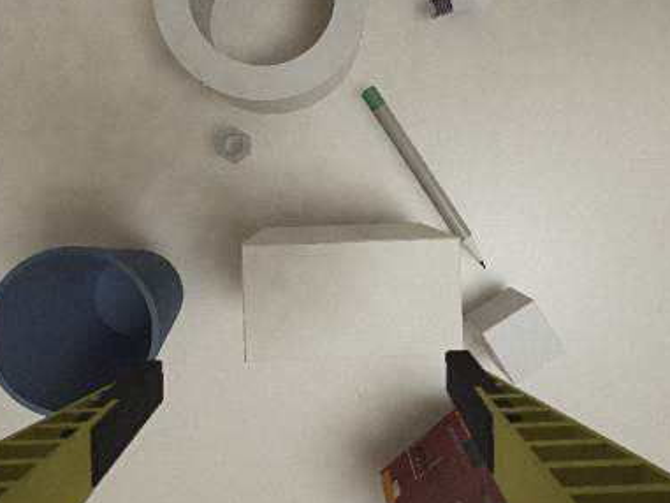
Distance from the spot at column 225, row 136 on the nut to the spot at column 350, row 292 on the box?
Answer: 131 millimetres
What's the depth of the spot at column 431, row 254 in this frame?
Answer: 211 millimetres
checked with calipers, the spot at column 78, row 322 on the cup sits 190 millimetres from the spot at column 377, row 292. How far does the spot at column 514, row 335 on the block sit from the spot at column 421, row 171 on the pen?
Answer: 113 millimetres
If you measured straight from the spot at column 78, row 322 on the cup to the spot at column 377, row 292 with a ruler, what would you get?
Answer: 190 millimetres
